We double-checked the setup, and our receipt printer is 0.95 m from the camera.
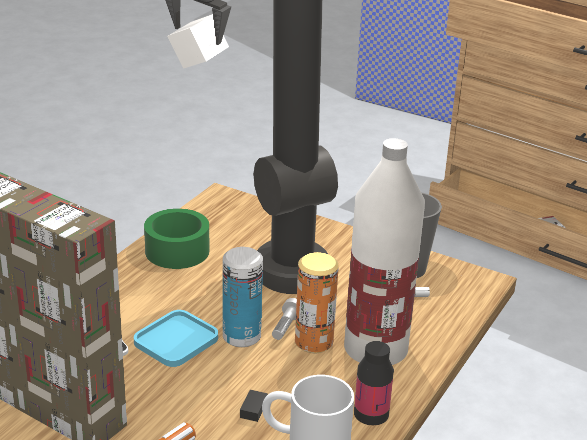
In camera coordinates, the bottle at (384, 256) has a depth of 1.32 m.
